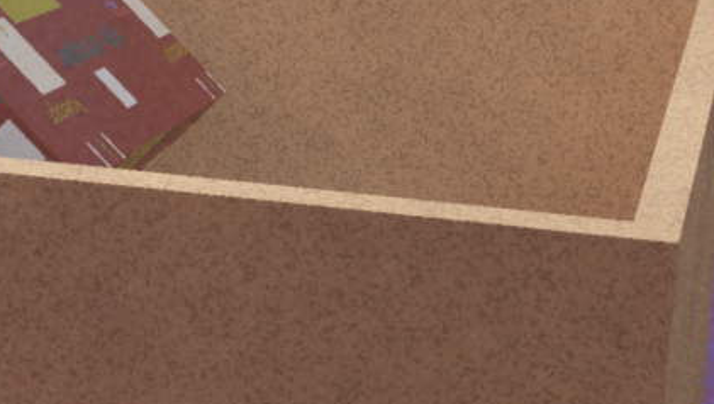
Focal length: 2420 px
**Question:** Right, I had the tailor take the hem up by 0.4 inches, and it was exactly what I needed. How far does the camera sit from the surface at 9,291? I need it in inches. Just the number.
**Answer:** 22.5

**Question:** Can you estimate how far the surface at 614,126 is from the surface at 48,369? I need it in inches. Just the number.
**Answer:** 10.7

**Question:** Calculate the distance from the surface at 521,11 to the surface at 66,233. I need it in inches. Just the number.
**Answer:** 10.2

